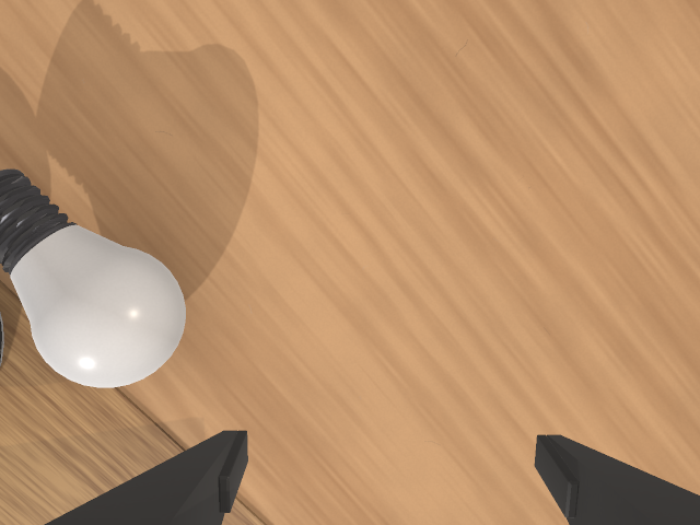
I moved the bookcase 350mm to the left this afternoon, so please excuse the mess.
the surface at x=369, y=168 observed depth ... 188mm
